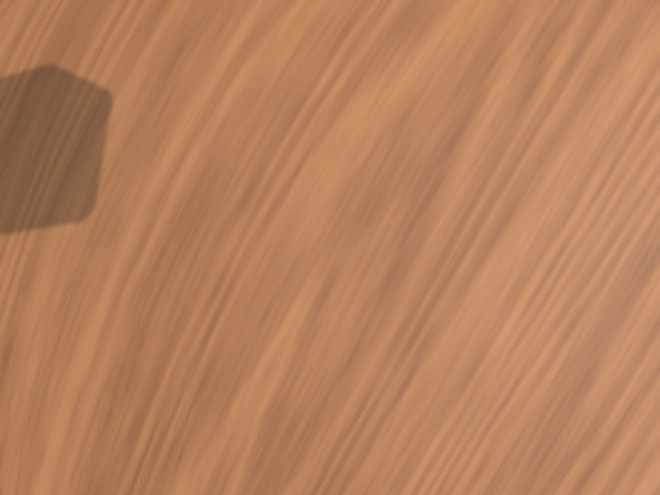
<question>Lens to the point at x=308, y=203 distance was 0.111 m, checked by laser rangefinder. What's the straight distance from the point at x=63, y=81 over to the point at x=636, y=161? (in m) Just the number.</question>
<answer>0.114</answer>
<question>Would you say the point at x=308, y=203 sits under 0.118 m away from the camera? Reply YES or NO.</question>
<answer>YES</answer>
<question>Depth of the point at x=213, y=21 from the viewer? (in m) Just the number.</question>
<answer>0.112</answer>
